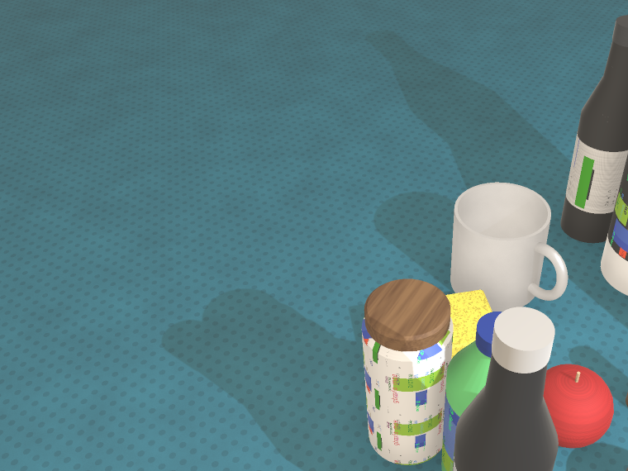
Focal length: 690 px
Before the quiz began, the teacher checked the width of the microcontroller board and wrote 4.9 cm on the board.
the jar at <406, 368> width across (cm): 5.8
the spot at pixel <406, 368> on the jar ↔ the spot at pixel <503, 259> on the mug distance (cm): 20.3
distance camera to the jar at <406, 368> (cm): 46.8
